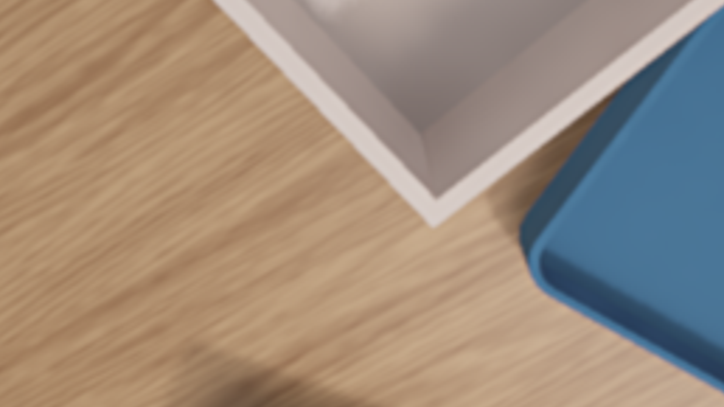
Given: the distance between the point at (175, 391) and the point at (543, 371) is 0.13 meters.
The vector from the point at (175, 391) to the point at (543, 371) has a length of 0.13 meters.
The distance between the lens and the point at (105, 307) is 0.38 meters.
